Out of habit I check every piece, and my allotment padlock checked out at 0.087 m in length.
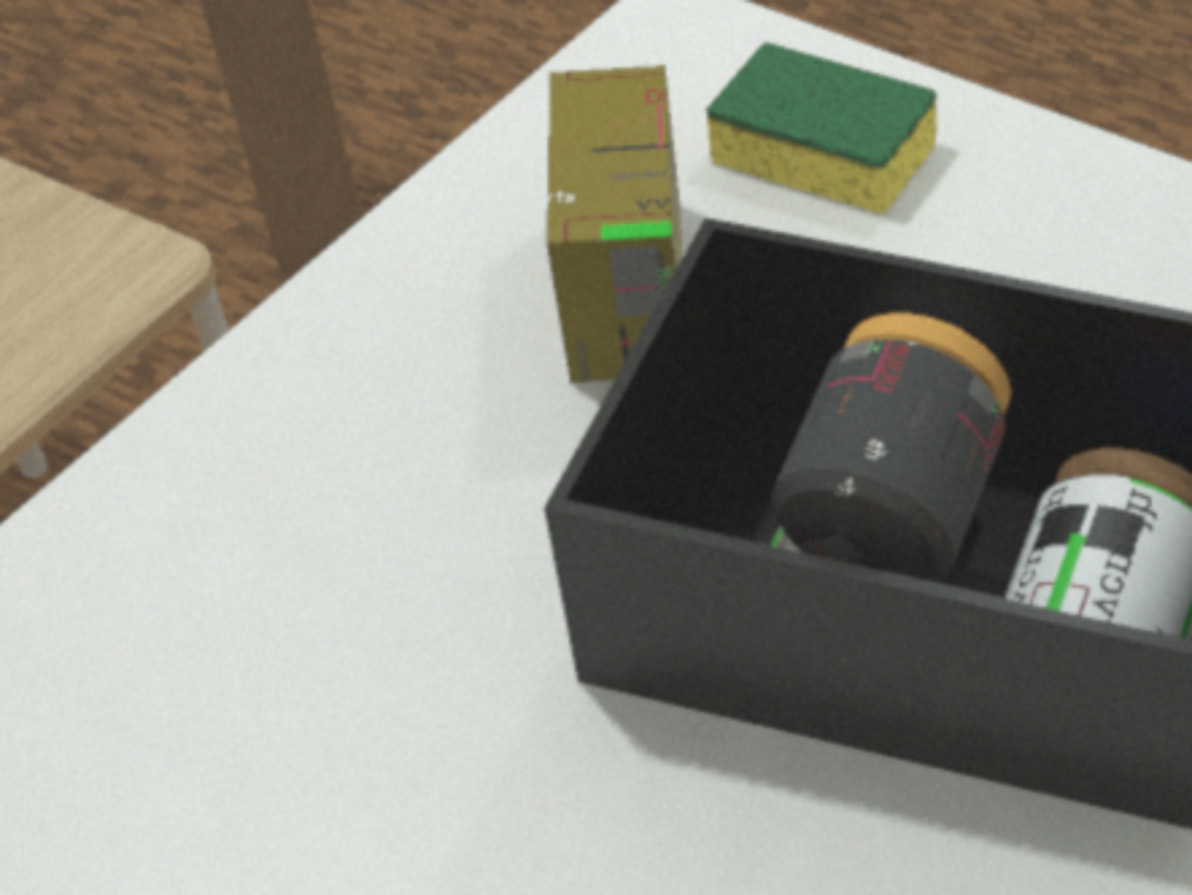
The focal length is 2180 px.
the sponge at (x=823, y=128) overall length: 0.123 m.
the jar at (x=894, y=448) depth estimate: 0.914 m.
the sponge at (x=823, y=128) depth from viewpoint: 1.229 m.
